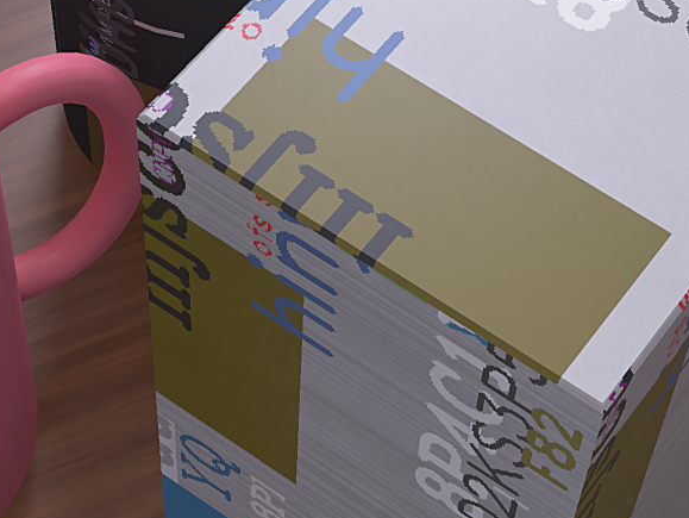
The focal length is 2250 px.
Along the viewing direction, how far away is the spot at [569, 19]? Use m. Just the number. 0.3
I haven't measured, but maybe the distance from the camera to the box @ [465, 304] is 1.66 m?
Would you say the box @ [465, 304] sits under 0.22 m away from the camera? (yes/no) No.
